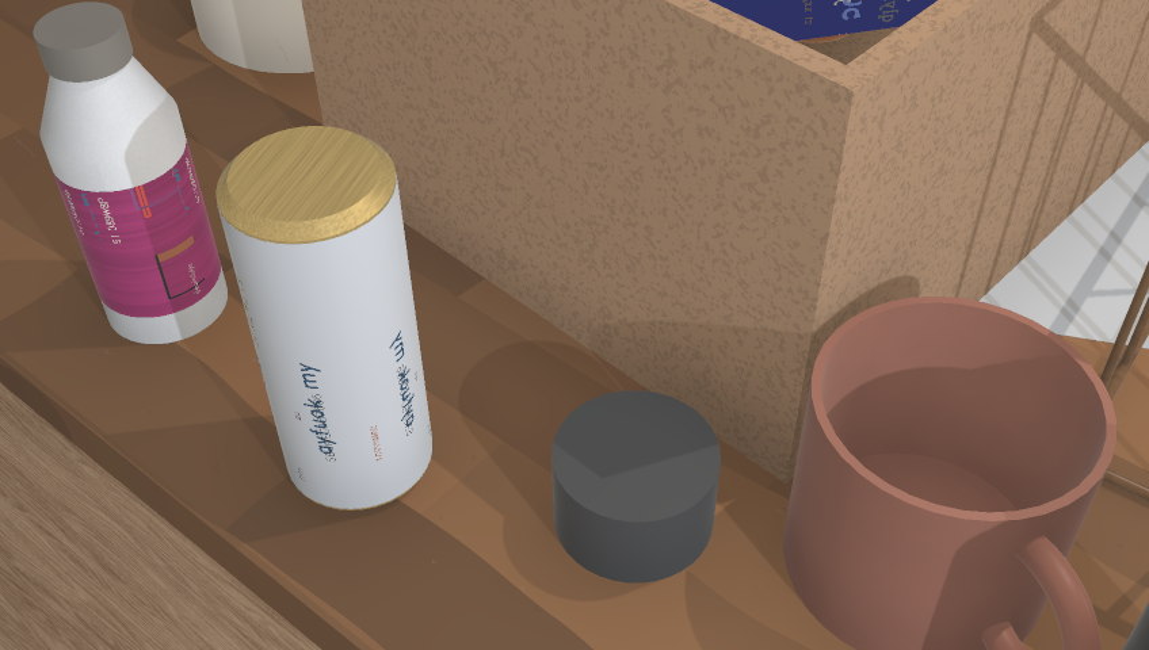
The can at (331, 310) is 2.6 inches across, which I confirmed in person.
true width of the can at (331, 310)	2.6 inches.
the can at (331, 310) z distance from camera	19.6 inches.
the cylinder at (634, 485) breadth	2.7 inches.
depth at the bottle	23.4 inches.
